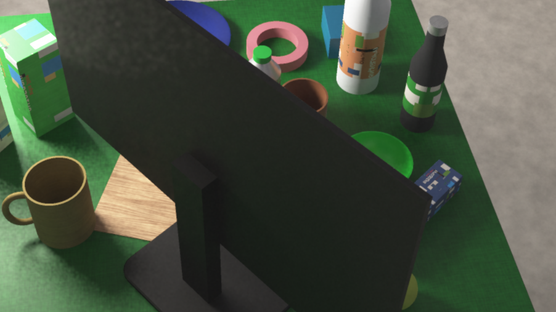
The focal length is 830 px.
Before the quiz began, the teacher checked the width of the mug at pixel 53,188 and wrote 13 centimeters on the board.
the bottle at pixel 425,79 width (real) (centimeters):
6
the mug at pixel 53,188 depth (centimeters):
125
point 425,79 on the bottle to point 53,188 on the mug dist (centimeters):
60
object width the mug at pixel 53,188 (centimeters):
13
